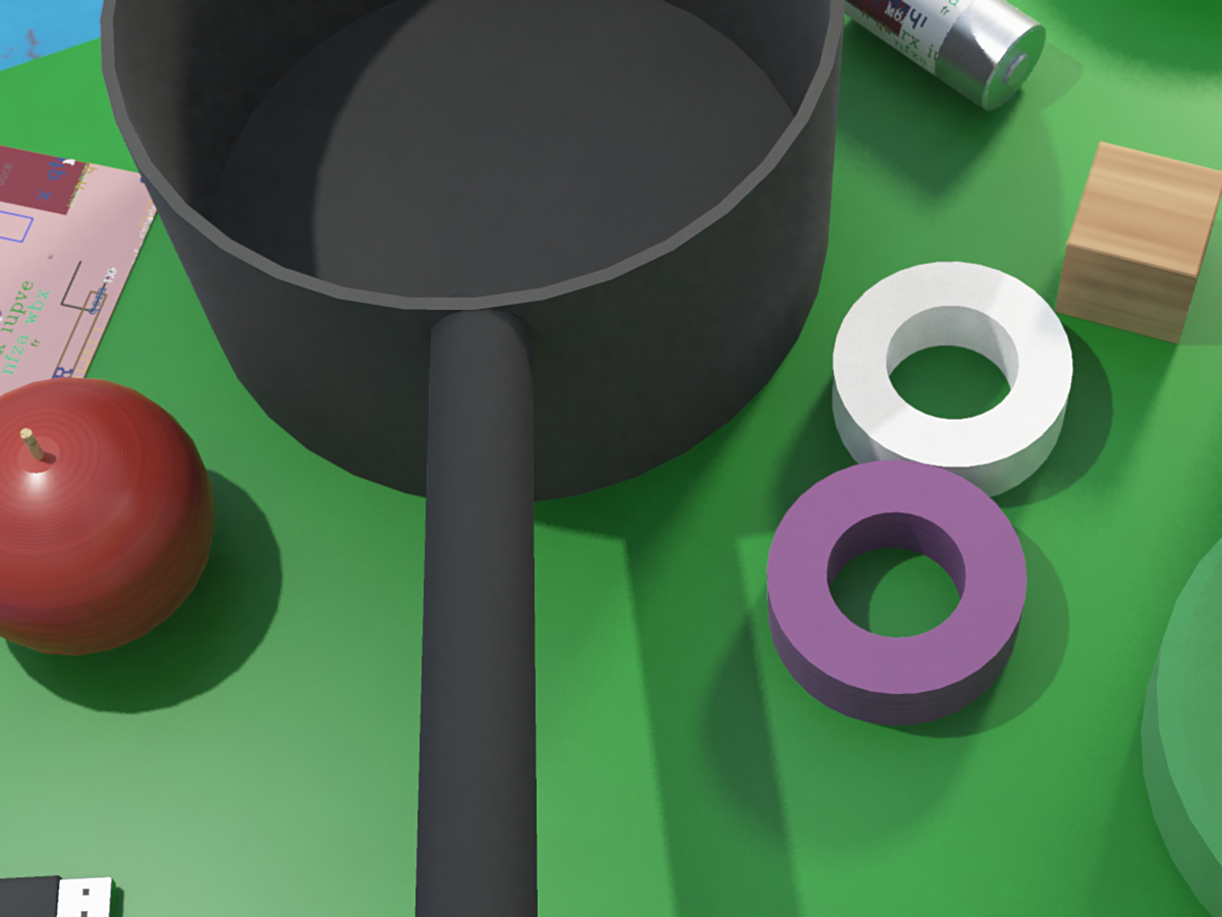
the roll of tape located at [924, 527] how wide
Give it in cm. 5.9
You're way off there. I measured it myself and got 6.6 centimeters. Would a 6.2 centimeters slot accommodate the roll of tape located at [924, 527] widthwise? nope
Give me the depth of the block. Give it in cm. 65.3
